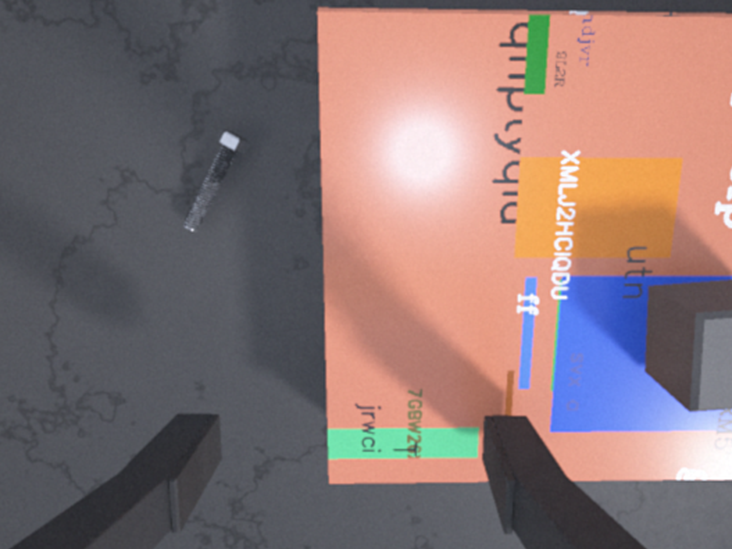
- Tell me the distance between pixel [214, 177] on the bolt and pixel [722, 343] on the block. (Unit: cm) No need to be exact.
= 14
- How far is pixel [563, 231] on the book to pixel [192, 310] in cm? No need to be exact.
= 11
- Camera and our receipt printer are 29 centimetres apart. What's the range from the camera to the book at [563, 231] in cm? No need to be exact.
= 13
